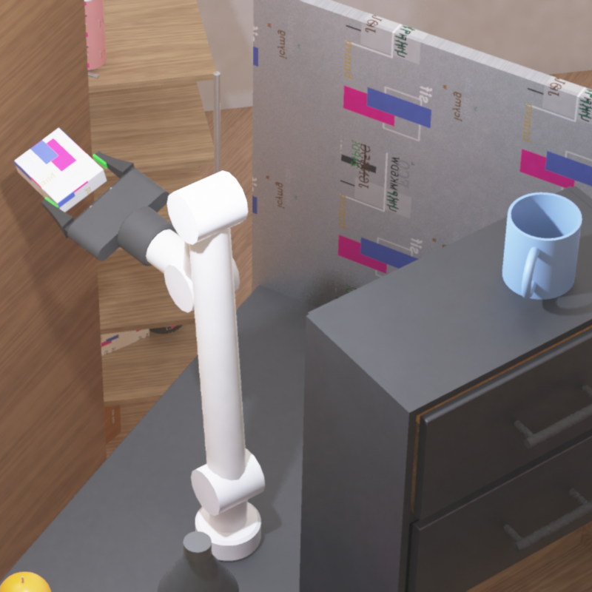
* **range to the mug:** 2.67 metres
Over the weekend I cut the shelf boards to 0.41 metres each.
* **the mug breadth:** 0.08 metres
